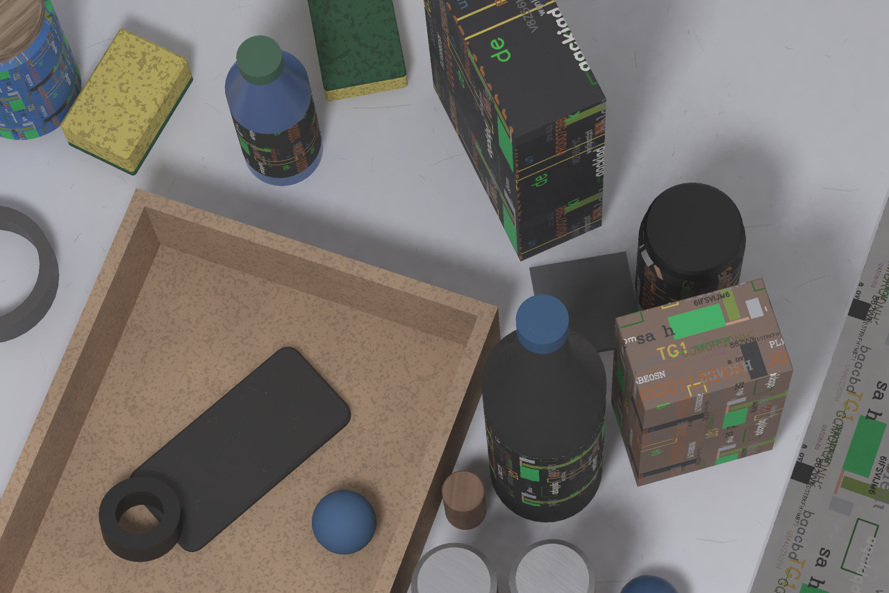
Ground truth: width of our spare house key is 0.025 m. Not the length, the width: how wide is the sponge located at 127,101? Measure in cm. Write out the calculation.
Depth: about 180.9 cm
Edges: (89, 78), (165, 124)
Apparent size = sqrt((165 - 89)^2 + (124 - 78)^2) = 89 px
Focal length: about 2560 px
True size = depth * apparent size / focal length = 180.9 * 89 / 2560 = 6.3 cm
